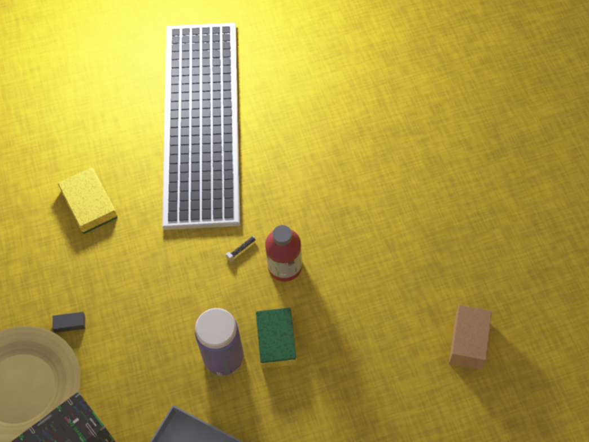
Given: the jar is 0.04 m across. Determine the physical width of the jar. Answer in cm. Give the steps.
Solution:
True size = 4.0 cm, as given
There's nothing to calculate: the width is 4.0 cm.
